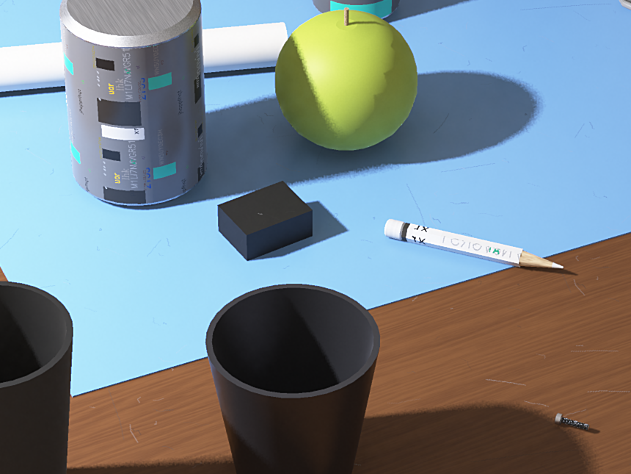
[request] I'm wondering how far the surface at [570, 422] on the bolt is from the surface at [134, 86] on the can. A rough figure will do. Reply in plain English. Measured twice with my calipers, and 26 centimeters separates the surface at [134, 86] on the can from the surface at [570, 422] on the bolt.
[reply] Straight line: 26 centimeters.
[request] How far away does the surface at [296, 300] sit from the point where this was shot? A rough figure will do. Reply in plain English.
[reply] 103 centimeters.
